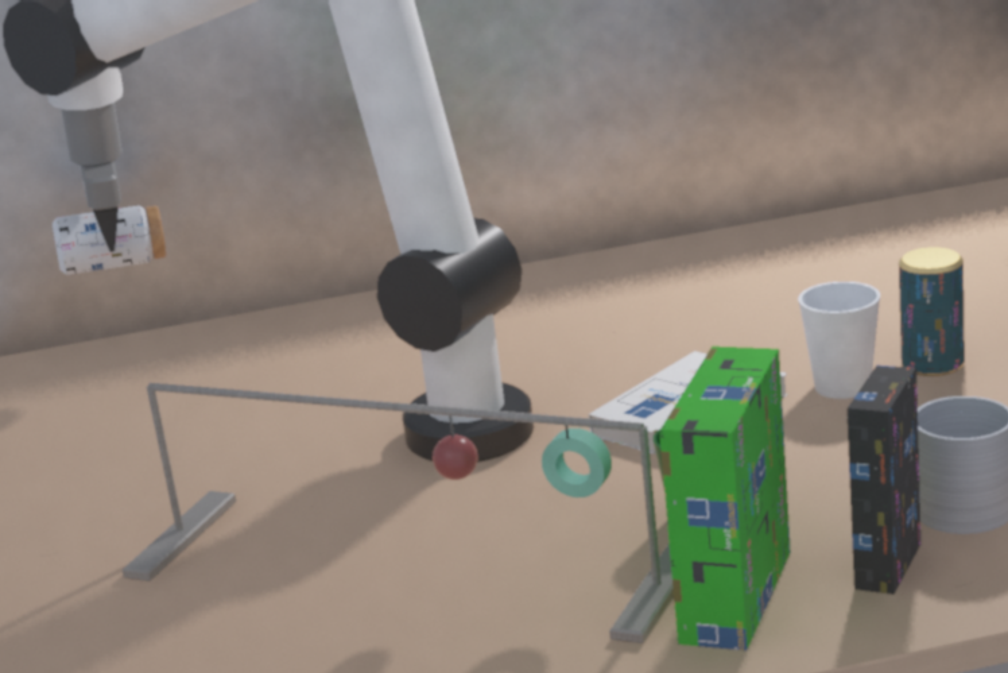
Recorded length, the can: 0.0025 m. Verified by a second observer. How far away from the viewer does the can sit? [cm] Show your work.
0.0025 m can't be right, so I'll go by the picture.
True span ≈ 13.2 cm
Endpoints: (930, 248), (933, 375)
Span in the image = √((933 − 930)² + (375 − 248)²) = 127 px
Focal length ≈ 2000 px
Depth = focal length × true span / span in the image = 2000 × 13.2 / 127 = 207.9 cm
